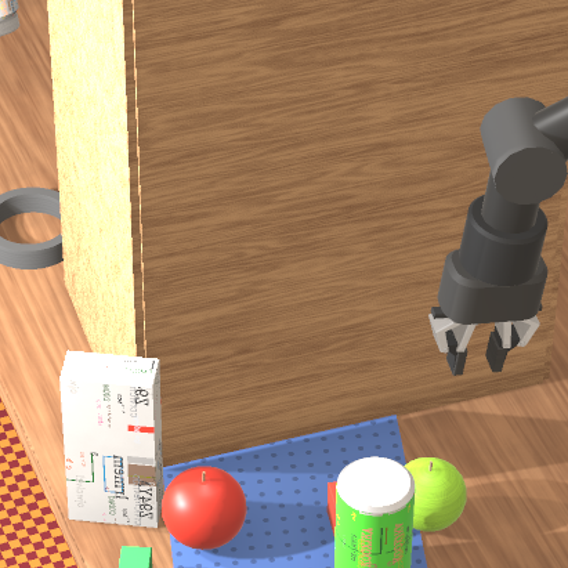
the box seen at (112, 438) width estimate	0.08m.
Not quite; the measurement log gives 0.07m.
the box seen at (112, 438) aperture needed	0.07m.
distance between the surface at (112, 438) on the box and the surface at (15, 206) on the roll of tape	0.37m.
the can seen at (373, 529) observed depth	1.93m.
